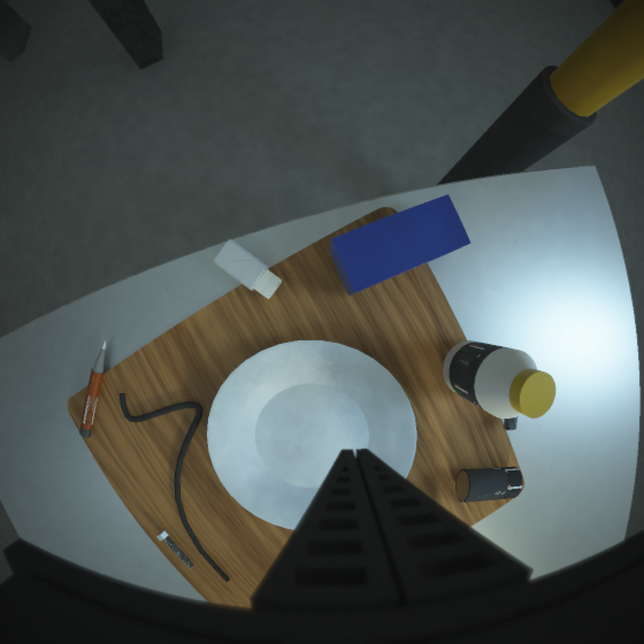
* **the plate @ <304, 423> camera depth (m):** 0.281
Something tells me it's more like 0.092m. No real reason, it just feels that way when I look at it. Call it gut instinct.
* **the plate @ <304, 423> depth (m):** 0.281
